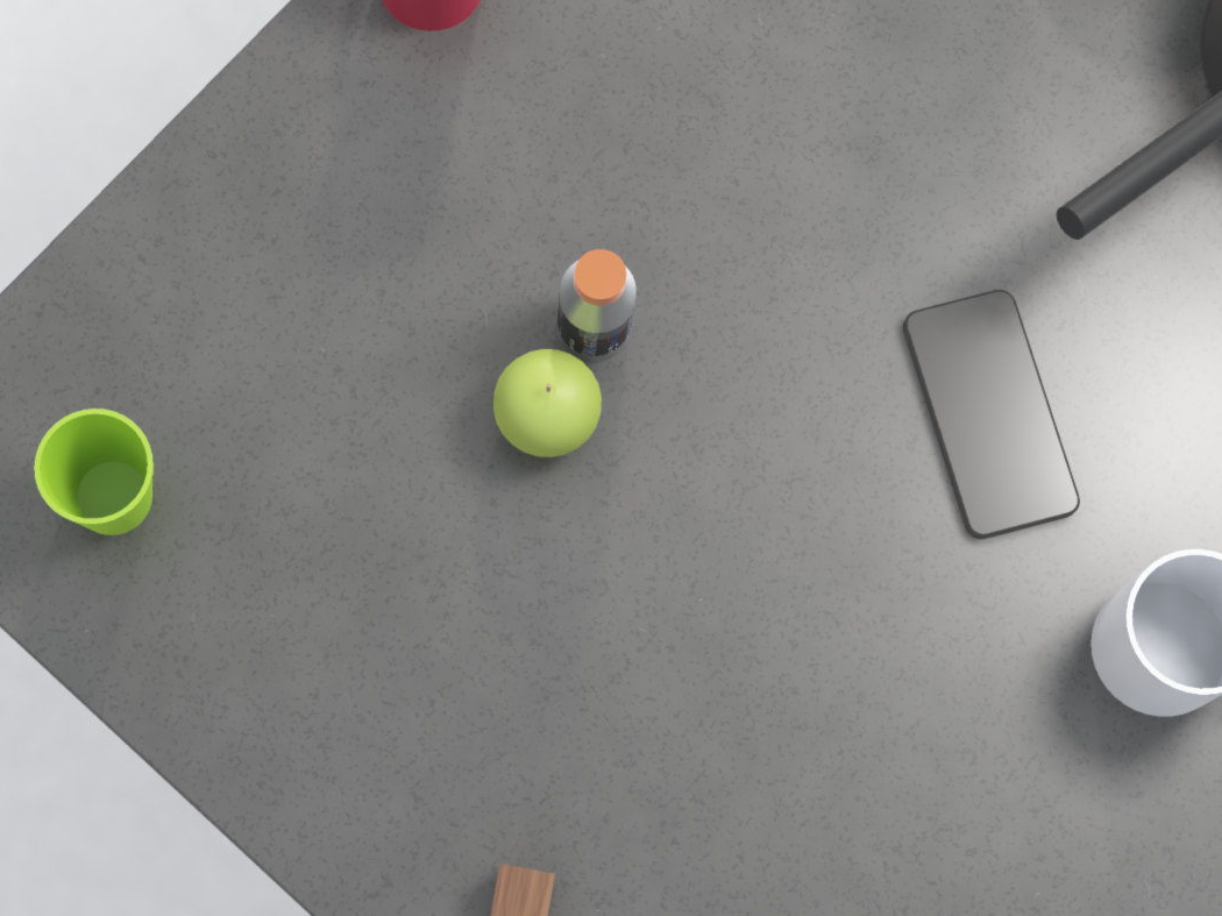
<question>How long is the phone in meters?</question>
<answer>Approximately 0.15 m.</answer>
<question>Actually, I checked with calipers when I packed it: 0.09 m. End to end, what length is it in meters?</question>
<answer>It's 0.09 m long.</answer>
